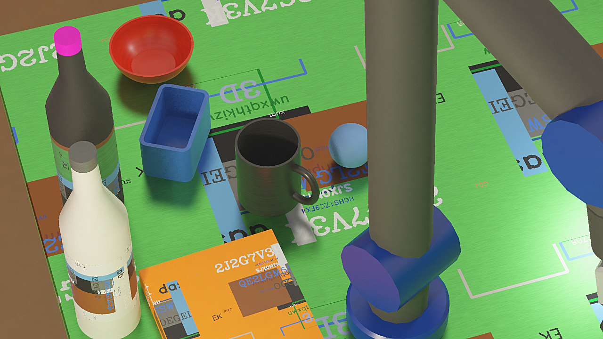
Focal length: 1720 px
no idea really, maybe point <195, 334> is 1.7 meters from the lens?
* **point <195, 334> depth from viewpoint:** 1.99 meters
